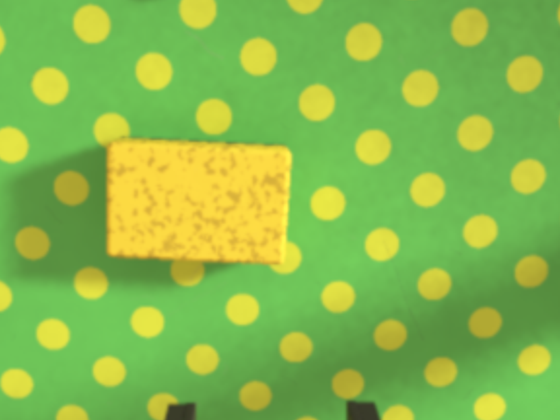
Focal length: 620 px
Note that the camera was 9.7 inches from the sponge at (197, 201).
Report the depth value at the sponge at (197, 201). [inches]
9.7
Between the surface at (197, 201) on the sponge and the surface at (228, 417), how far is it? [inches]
4.5
